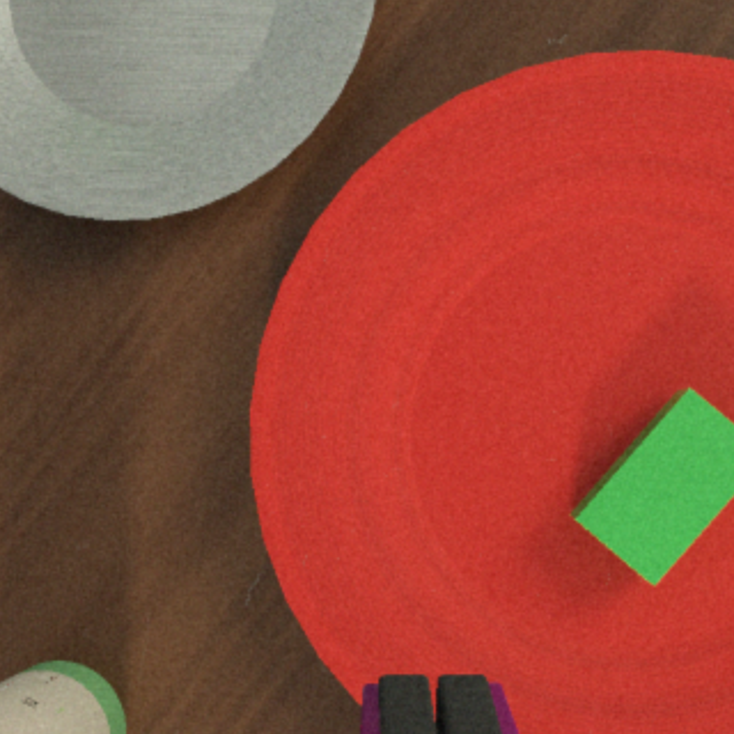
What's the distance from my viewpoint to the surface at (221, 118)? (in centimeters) 33.9
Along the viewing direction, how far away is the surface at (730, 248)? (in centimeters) 32.2
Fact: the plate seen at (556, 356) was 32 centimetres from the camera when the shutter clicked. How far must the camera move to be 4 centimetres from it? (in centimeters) 28
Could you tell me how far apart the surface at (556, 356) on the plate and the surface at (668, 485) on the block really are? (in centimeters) 5.5
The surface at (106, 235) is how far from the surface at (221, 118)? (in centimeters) 5.7
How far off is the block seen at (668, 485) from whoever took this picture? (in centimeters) 29.6
